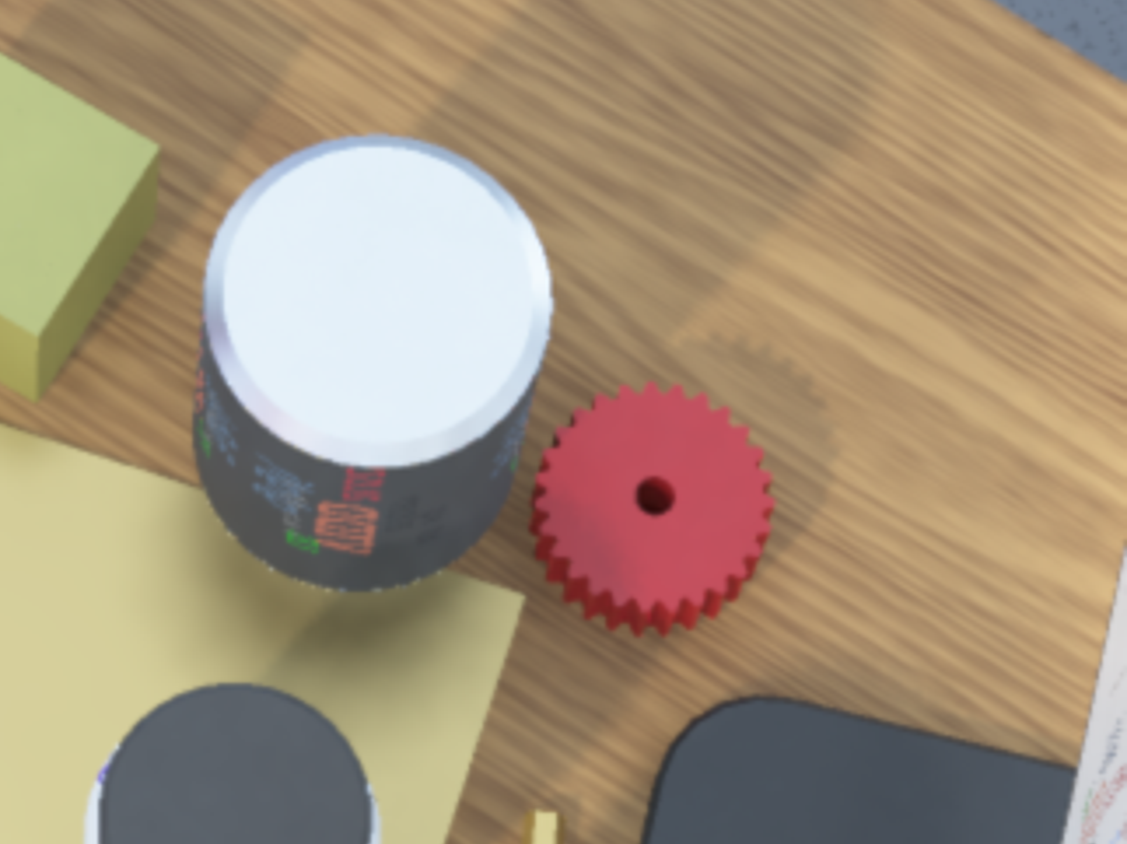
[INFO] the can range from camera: 156 cm
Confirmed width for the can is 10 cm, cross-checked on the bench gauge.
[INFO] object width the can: 10 cm
